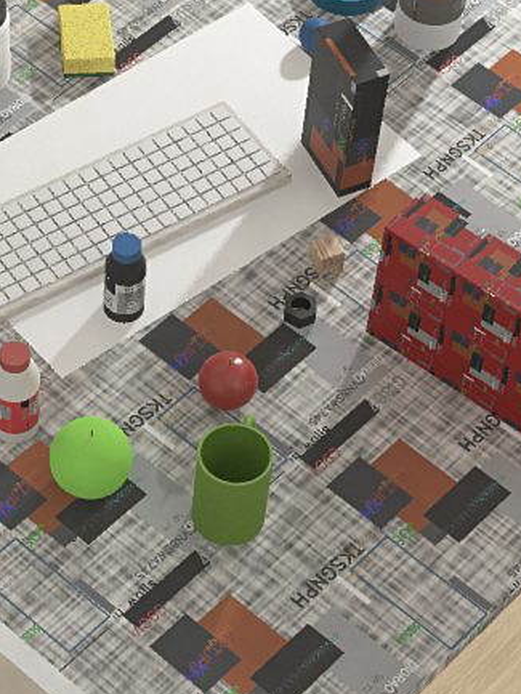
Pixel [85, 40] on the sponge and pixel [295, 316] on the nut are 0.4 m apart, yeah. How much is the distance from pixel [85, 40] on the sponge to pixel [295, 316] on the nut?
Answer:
It's 0.4 m.
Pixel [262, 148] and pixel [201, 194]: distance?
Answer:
0.1 m
